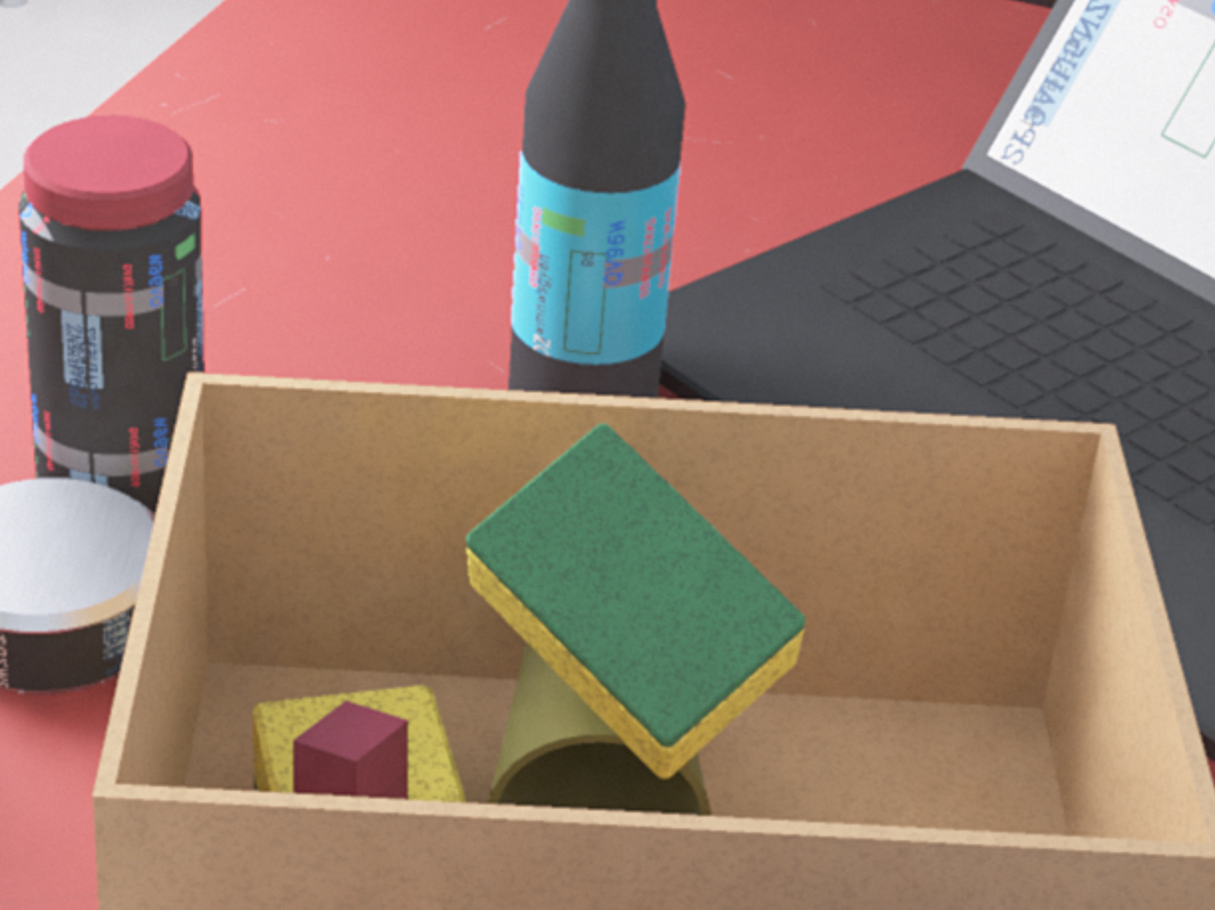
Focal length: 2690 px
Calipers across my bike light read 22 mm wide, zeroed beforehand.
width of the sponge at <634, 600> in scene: 63 mm
